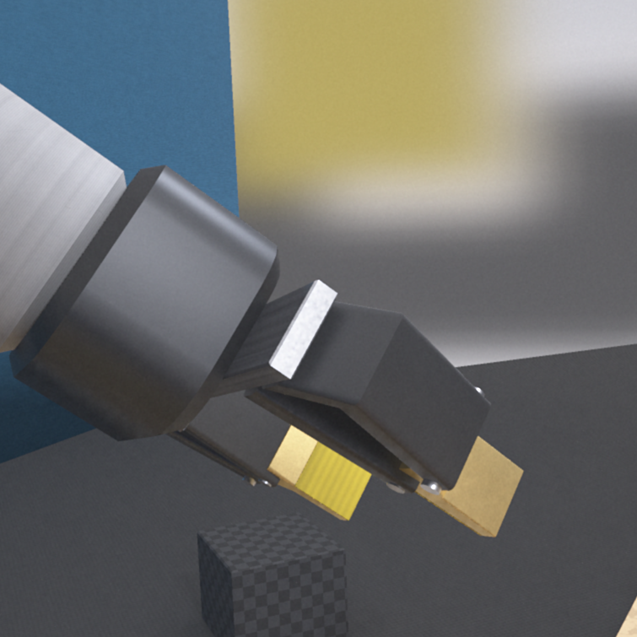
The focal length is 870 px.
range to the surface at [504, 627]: 214.2 centimeters
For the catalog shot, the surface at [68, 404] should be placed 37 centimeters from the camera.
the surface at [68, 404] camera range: 22.6 centimeters
